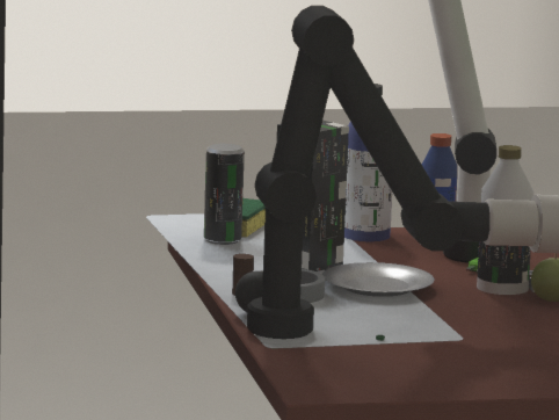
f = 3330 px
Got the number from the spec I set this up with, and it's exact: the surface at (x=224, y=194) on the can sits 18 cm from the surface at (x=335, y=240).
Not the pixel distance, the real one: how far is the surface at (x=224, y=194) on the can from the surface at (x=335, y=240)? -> 18 cm
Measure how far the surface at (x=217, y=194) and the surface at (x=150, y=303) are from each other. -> roughly 249 cm
